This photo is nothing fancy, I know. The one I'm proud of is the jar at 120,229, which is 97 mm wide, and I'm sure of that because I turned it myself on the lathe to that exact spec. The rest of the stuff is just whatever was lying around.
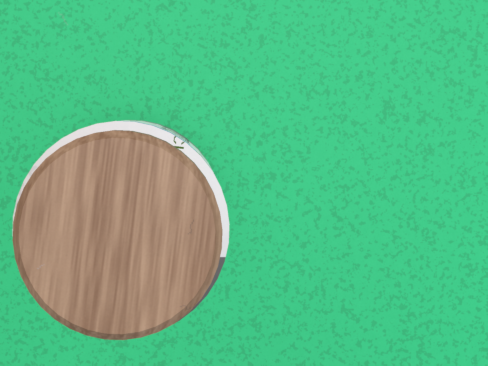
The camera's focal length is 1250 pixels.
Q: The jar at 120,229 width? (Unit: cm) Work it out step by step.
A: Real size ≈ 9.7 cm (your figure)
Answer: 9.7 cm
